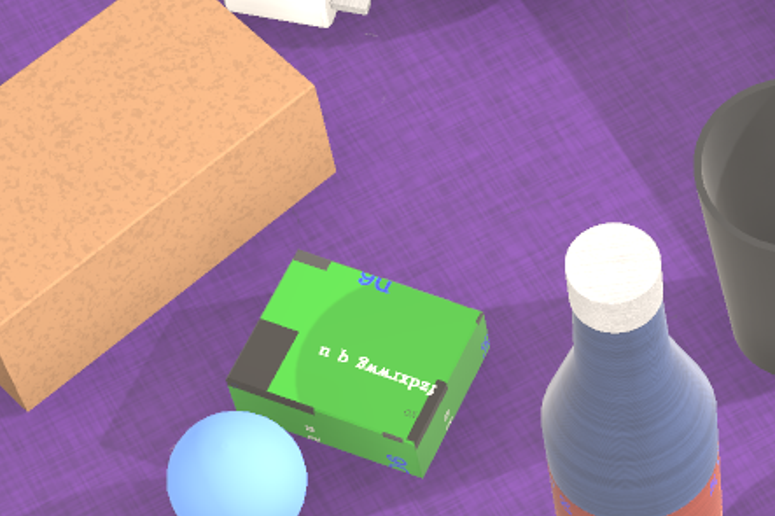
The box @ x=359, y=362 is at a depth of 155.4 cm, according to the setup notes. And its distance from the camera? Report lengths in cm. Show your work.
Depth ≈ 155.4 cm (given)
There's nothing to calculate: the depth is 155.4 cm.
